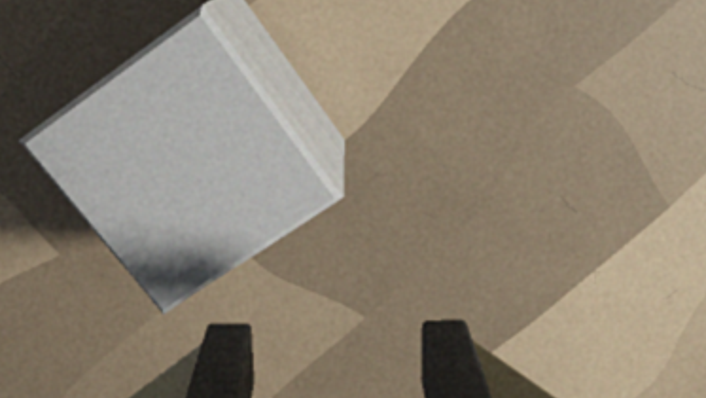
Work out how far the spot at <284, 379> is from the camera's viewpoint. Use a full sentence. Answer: The spot at <284, 379> sits 21.7 centimetres from the camera.
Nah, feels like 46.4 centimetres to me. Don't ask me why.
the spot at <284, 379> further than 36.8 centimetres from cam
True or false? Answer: False.
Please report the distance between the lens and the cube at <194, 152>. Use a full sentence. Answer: The cube at <194, 152> is at a depth of 14.9 centimetres.
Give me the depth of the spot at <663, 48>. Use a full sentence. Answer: Relative to the camera, the spot at <663, 48> sits at a depth of 18.7 centimetres.
